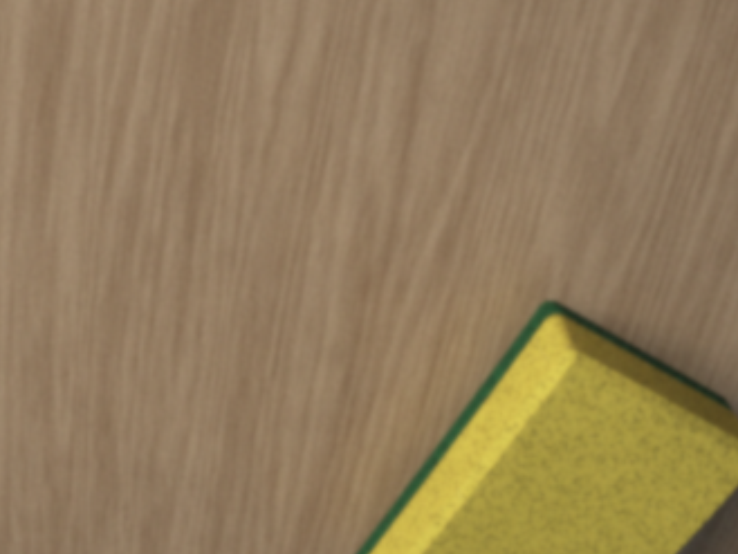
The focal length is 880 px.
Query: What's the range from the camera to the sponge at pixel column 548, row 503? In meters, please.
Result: 0.18
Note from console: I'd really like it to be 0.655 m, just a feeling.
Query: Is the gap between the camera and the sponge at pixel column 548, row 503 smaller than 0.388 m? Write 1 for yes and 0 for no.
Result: 1
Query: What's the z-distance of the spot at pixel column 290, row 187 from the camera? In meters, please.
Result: 0.178
